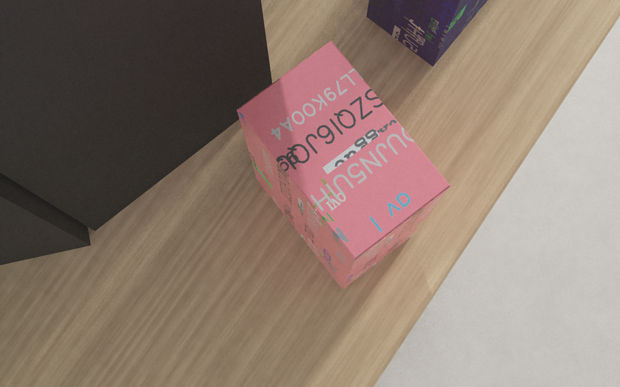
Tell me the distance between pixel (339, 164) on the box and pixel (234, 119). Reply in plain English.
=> I get 18.7 centimetres.
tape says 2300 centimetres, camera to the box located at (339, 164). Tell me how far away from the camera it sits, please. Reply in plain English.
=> I think there's been a mix-up: it looks like 42.7 centimetres, not 2300 centimetres.
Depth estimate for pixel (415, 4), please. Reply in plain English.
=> 54.7 centimetres.
